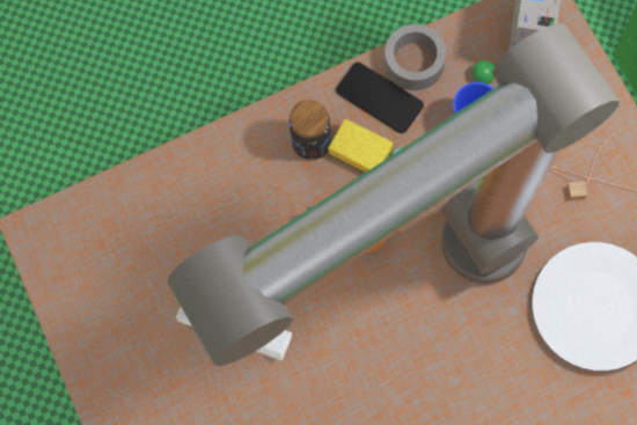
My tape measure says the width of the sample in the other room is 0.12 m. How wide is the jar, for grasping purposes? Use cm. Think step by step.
Distance from the camera ≈ 217.9 cm
Endpoints: (290, 129), (330, 129)
Size in the image = 330 - 290 = 40 px
Focal length ≈ 1330 px
True size = distance from the camera · size in the image / focal length = 217.9 · 40 / 1330 = 6.6 cm
